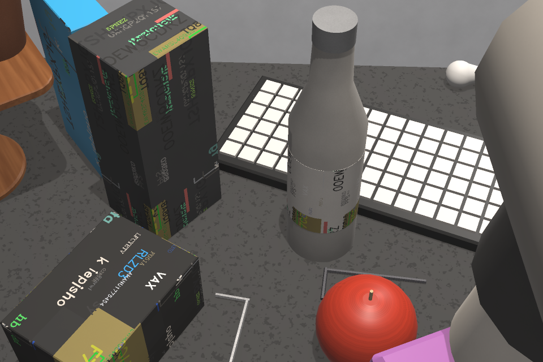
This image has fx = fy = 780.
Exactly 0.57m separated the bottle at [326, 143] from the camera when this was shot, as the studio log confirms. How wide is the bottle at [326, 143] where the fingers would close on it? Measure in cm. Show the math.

Distance from the camera = 57.0 cm, as given
Opposite edges: (288, 132), (366, 134)
Apparent span = sqrt((366 - 288)^2 + (134 - 132)^2) = 78 px
Actual span = distance from the camera * apparent span / focal length = 57.0 * 78 / 780 = 5.7 cm
